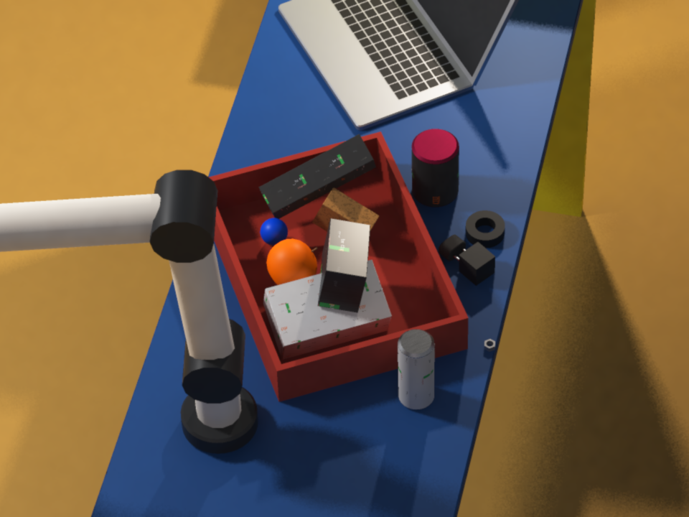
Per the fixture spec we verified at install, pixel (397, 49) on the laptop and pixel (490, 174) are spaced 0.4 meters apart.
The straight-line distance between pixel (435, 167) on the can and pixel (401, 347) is 0.5 meters.
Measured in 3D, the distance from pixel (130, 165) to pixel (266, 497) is 1.9 meters.
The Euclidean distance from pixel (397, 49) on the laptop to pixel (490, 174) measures 0.4 meters.
